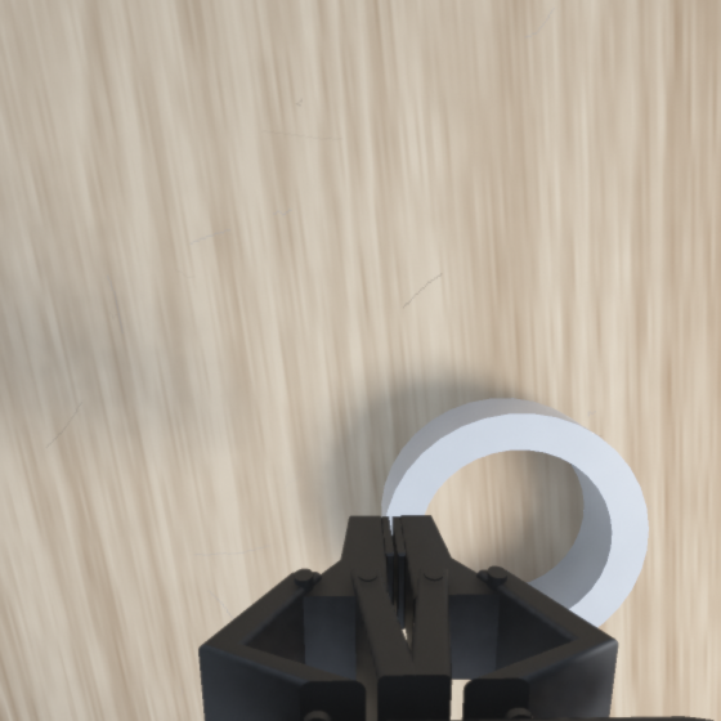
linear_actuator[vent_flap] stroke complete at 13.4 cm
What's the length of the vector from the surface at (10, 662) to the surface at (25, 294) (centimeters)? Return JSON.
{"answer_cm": 17.6}

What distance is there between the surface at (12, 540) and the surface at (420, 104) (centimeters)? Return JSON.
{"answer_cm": 25.8}

